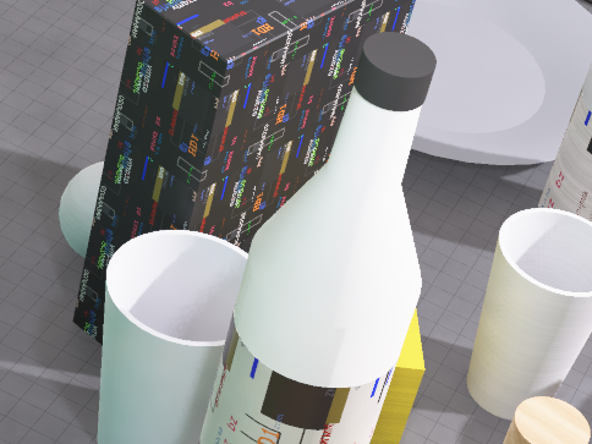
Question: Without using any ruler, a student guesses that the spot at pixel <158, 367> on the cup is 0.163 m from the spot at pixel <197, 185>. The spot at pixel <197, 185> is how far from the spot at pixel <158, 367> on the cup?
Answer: Approximately 0.091 m

